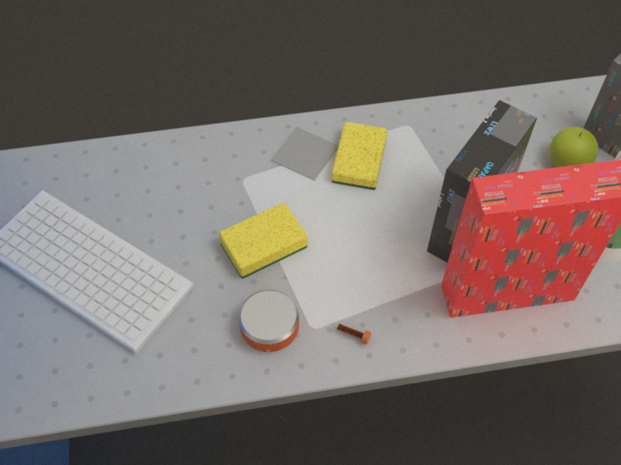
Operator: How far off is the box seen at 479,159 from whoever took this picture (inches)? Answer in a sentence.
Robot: The distance between the lens and the box seen at 479,159 is 42 inches.
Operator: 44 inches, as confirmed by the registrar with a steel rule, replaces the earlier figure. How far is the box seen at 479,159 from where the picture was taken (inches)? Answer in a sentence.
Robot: In camera coordinates, the box seen at 479,159 has a depth of 44 inches.
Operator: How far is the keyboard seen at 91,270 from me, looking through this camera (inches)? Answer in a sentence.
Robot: Along the camera's viewing axis, the keyboard seen at 91,270 is 49 inches out.
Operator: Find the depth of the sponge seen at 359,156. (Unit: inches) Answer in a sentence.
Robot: The camera is separated from the sponge seen at 359,156 by 54 inches.
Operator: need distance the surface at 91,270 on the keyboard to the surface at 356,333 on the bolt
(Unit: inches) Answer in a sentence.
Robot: The surface at 91,270 on the keyboard and the surface at 356,333 on the bolt are 17 inches apart.
